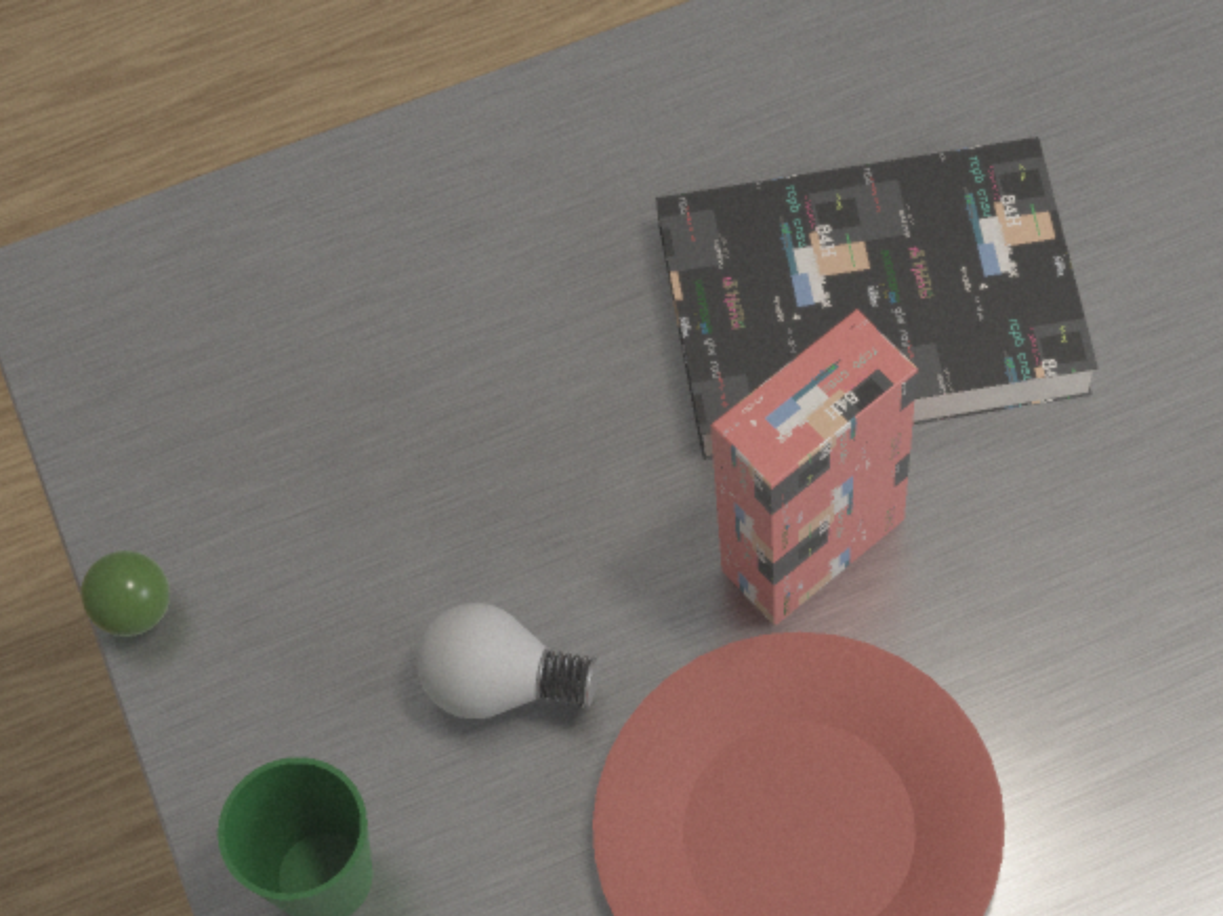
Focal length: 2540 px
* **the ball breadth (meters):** 0.04
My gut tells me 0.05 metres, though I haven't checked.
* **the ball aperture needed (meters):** 0.04
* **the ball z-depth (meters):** 1.24
